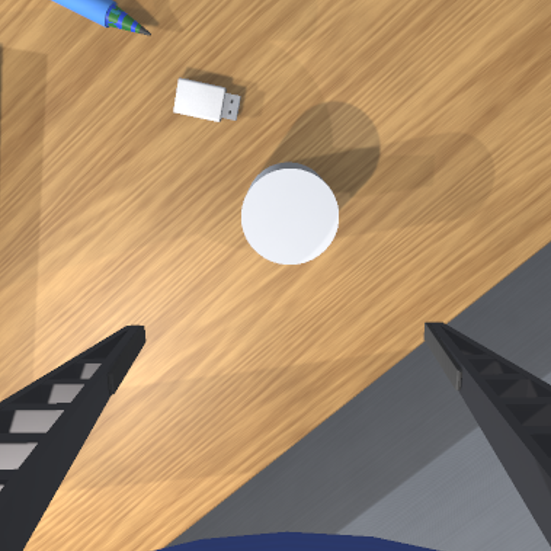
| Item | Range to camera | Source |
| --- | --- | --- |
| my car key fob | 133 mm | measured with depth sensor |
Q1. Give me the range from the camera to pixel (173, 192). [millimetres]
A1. Roughly 292 mm.

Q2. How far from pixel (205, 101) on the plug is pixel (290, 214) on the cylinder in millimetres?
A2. I get 83 mm.

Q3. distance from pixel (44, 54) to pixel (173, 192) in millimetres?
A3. I get 105 mm.

